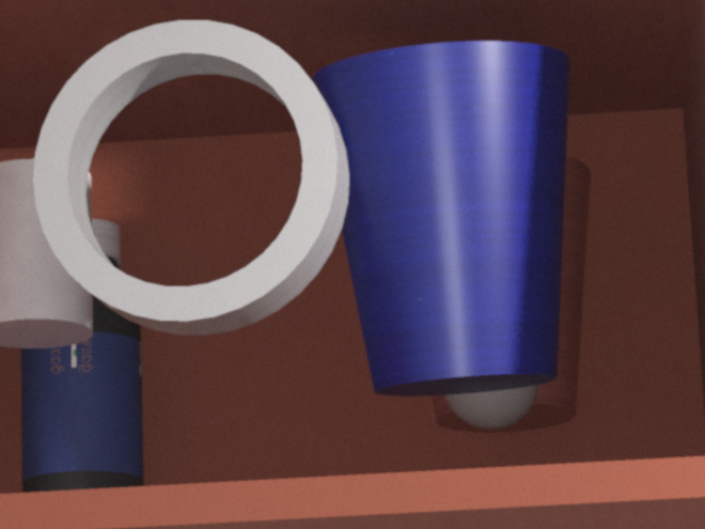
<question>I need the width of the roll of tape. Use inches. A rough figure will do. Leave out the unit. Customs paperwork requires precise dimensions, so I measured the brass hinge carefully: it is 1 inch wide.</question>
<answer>4</answer>
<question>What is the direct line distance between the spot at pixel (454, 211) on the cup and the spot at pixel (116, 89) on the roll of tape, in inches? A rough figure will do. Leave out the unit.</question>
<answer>5</answer>
